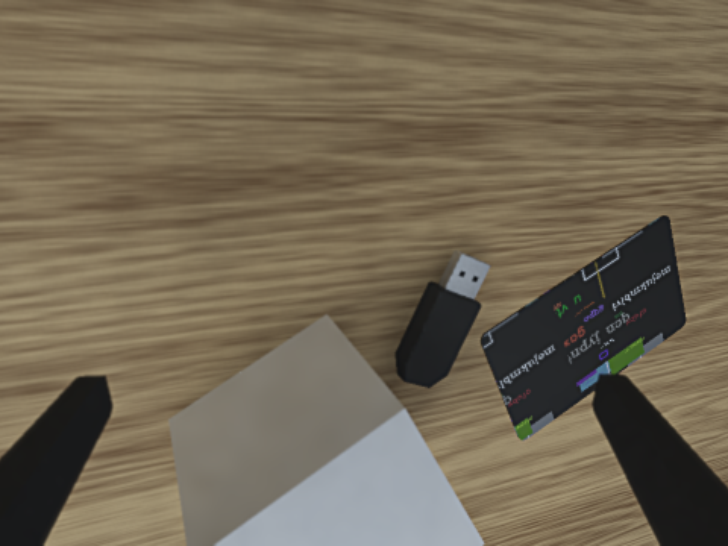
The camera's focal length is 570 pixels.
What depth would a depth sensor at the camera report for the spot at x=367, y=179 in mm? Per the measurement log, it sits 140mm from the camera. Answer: 140mm
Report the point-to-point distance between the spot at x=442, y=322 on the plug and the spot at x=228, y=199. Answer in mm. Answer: about 64mm
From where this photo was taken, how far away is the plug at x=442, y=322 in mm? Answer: about 153mm
